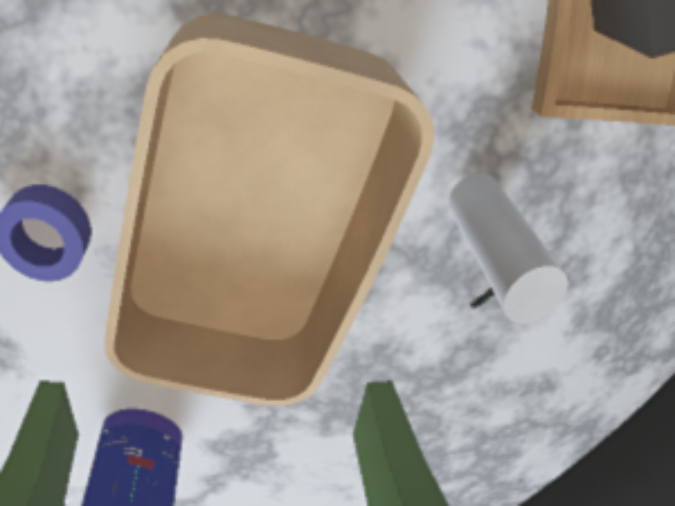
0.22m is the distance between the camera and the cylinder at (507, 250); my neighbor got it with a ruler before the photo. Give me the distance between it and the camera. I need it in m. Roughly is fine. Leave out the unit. 0.22
